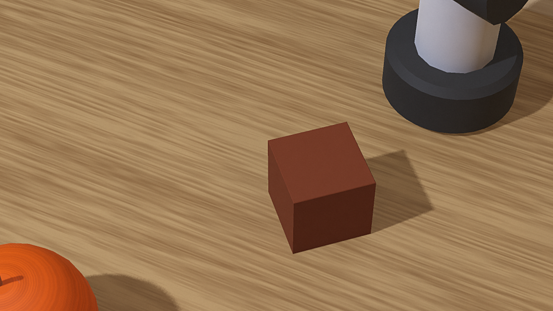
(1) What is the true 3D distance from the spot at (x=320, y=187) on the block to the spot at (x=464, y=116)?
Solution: about 108 mm
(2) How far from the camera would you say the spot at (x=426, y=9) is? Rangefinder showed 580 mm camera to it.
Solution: 580 mm
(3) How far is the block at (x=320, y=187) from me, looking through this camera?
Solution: about 538 mm
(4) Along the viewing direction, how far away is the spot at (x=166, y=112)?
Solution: about 627 mm
